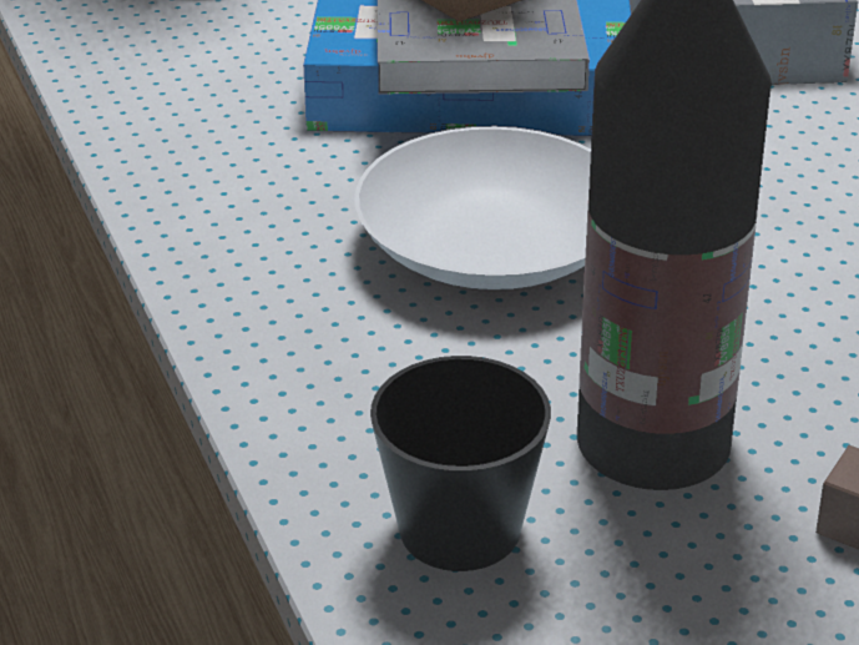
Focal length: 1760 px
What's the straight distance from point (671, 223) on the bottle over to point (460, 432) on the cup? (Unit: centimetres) Approximately 17.2 cm.
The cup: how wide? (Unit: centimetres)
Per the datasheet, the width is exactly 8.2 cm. 8.2 cm
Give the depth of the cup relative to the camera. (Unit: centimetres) Depth: 94.7 cm.
